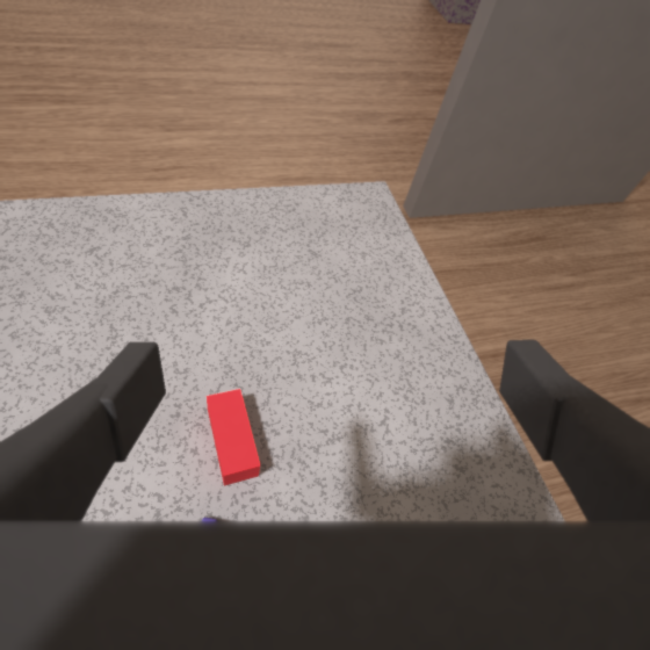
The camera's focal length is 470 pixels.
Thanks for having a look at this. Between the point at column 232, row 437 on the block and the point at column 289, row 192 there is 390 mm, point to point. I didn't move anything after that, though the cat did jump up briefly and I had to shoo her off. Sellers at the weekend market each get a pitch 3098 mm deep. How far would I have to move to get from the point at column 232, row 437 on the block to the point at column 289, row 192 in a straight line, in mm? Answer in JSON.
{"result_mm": 390}

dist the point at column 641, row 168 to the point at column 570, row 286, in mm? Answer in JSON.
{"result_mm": 715}

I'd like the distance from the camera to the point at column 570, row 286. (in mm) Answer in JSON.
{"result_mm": 1811}

